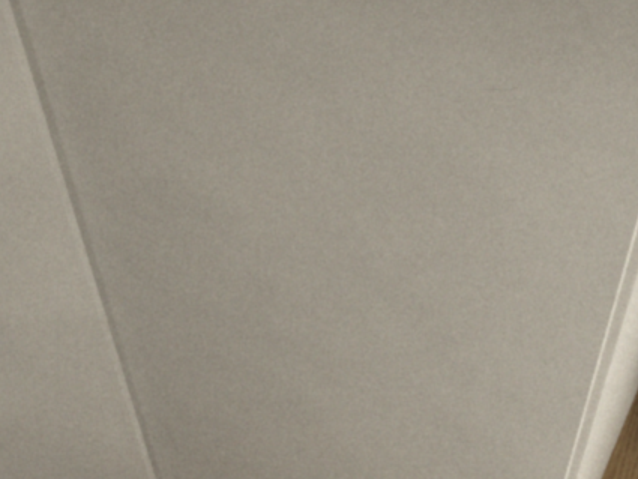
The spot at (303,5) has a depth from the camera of 16 inches.
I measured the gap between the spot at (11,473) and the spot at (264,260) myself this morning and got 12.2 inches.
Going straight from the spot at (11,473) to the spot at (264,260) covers 12.2 inches.
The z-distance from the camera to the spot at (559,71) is 15.6 inches.
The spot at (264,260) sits 21.8 inches from the camera.
